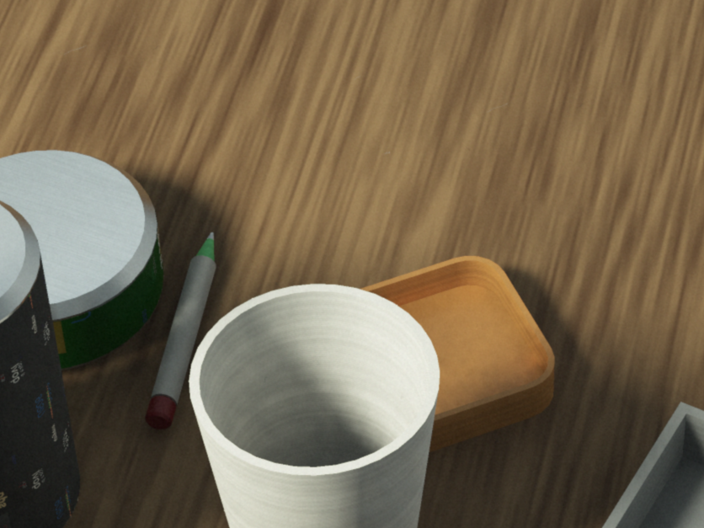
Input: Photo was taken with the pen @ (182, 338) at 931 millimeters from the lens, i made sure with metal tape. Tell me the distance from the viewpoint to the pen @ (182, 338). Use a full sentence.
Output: Relative to the camera, the pen @ (182, 338) sits at a depth of 931 millimeters.
